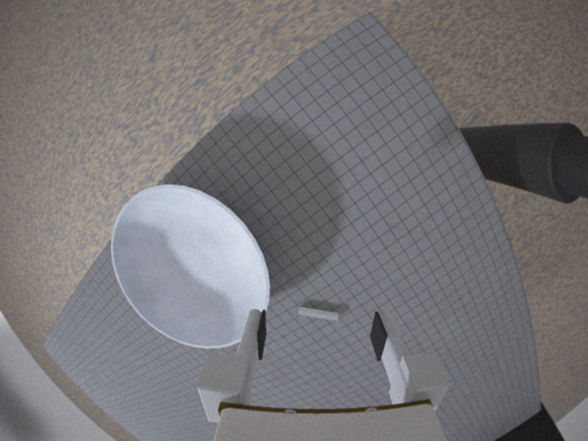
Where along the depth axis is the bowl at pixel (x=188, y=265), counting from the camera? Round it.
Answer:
Around 27 centimeters.
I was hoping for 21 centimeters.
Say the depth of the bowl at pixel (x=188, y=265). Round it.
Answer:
Around 27 centimeters.
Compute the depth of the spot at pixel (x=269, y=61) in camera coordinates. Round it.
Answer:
Around 105 centimeters.
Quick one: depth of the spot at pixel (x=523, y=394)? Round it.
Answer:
Around 29 centimeters.
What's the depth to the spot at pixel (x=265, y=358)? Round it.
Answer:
Around 30 centimeters.
